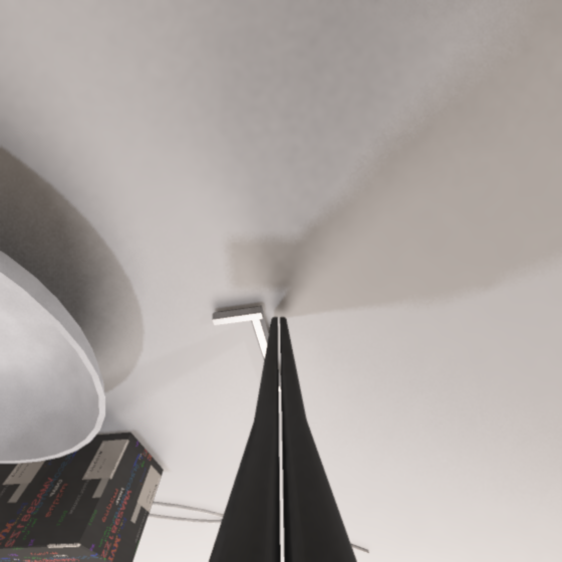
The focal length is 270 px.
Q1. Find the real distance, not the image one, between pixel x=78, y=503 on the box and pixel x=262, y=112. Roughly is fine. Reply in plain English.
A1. The straight-line distance between pixel x=78, y=503 on the box and pixel x=262, y=112 is 26 centimeters.

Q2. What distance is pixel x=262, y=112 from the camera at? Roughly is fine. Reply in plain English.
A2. Measured from the camera, pixel x=262, y=112 is 10 centimeters away.

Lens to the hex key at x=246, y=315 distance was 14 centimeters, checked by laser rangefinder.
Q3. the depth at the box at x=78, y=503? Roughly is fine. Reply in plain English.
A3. The camera sees the box at x=78, y=503 at a depth of 18 centimeters.

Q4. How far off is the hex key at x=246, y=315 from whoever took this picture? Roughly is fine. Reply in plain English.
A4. The hex key at x=246, y=315 has a depth from the camera of 14 centimeters.

